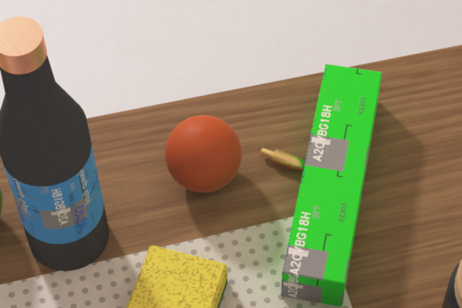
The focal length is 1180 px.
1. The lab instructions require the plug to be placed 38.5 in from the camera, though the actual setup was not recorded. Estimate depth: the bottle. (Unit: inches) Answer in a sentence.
Seen from the camera, the bottle lies at a depth of 29.2 in.
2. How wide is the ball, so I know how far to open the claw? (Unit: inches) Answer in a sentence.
The physical width of the ball comes out to 2.2 in.
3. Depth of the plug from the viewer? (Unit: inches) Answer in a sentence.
The camera sees the plug at a depth of 35.4 in.
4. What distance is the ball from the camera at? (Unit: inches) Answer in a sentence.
The z-distance from the camera to the ball is 33.6 in.
